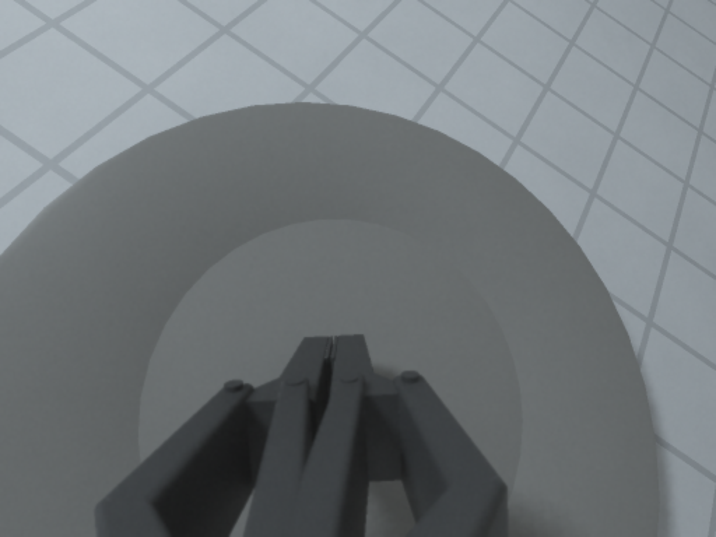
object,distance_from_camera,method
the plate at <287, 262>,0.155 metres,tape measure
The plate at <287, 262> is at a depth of 0.155 metres.
